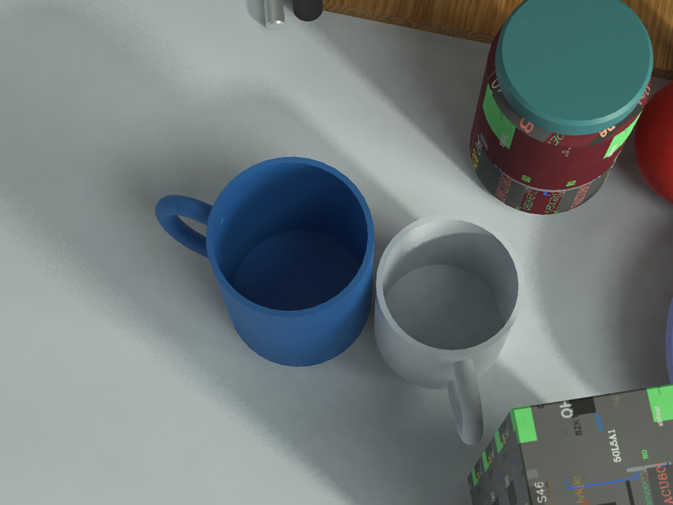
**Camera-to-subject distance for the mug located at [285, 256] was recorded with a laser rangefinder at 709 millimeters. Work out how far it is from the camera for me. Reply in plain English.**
The mug located at [285, 256] is at a depth of 709 millimeters.

